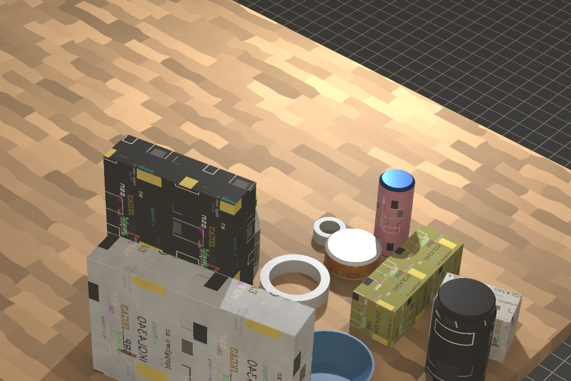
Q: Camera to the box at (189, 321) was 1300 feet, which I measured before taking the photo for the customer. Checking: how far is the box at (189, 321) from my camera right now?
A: Roughly 6 feet. The 1300 feet figure must have the wrong number or unit.
